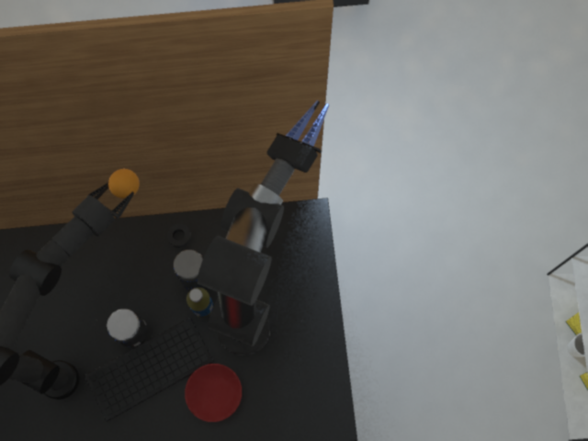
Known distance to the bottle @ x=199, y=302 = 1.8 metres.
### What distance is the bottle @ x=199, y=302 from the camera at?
Using the given value, 1.8 metres.

